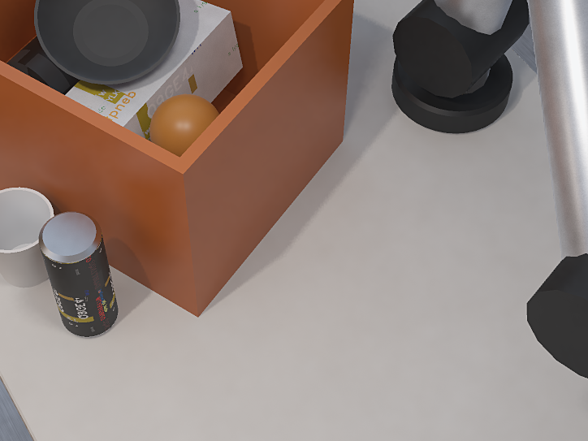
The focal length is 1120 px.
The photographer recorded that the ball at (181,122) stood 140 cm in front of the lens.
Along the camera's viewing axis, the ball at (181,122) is 140 cm out.
